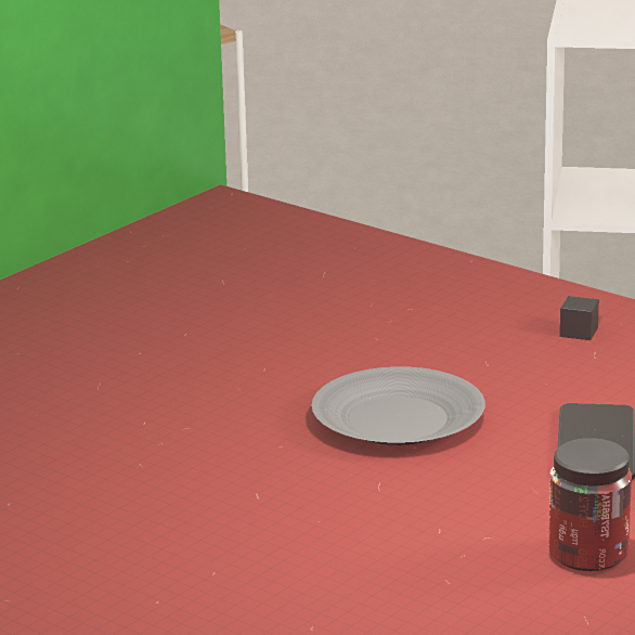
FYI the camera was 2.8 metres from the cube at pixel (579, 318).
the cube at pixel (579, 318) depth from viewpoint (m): 2.8
